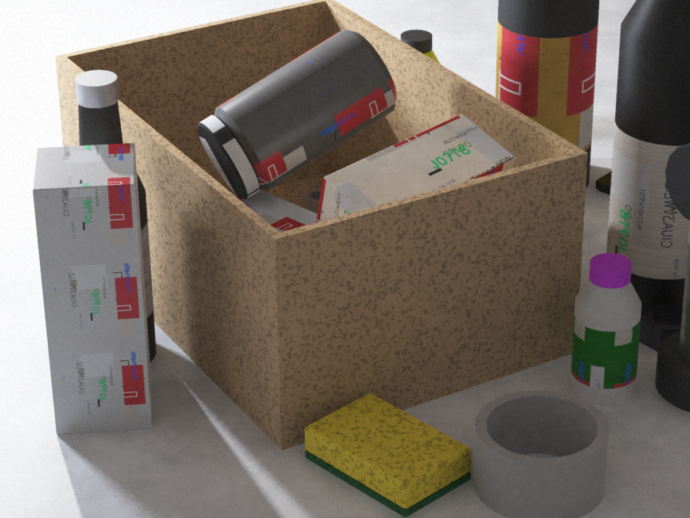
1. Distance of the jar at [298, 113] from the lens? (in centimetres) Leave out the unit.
145
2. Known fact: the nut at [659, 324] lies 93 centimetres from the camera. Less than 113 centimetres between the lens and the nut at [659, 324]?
yep
